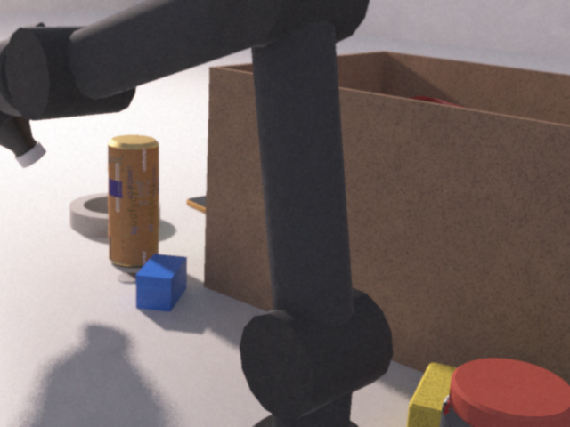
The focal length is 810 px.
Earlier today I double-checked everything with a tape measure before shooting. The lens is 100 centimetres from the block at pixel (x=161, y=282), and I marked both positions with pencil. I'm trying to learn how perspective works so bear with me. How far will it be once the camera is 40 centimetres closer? 60 centimetres
